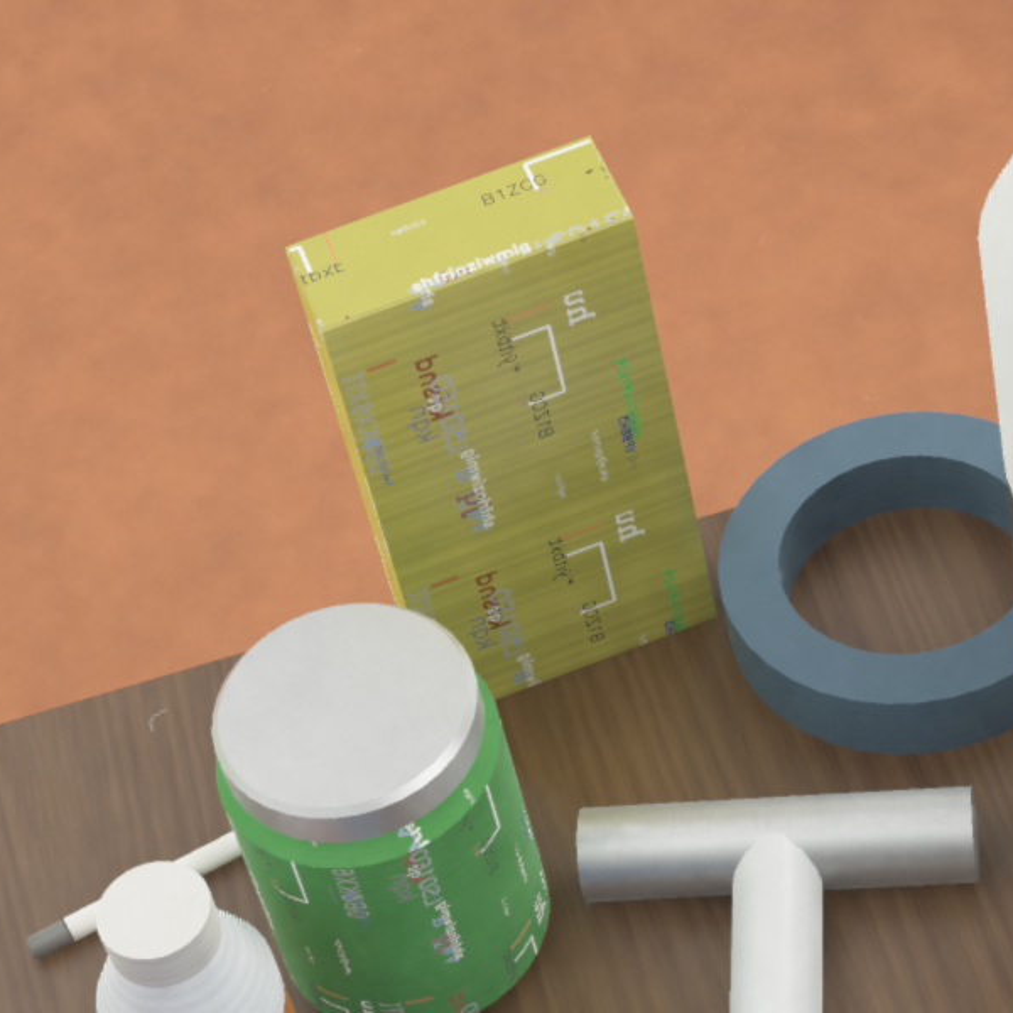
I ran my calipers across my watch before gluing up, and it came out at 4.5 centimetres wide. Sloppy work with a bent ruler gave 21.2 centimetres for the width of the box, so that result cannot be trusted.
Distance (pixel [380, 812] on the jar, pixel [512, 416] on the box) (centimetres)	12.9
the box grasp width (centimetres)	9.1
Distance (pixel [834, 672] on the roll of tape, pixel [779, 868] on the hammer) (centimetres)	7
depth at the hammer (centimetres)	103.4
